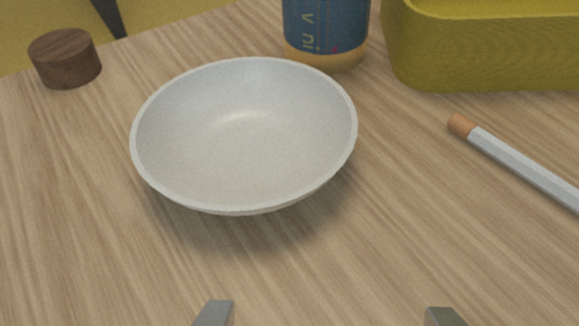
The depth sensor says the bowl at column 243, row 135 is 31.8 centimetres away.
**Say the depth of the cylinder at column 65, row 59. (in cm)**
35.2 centimetres

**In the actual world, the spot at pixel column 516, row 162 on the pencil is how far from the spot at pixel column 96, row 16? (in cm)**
281.1 centimetres

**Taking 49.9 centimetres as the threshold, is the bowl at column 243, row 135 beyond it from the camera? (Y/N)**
N

